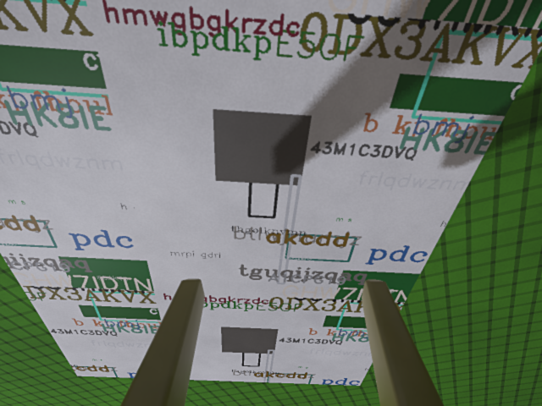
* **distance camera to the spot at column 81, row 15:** 0.106m
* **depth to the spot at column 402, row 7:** 0.104m
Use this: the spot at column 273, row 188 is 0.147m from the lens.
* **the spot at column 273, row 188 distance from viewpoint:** 0.147m
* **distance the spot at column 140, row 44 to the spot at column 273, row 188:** 0.07m
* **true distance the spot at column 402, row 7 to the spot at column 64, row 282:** 0.198m
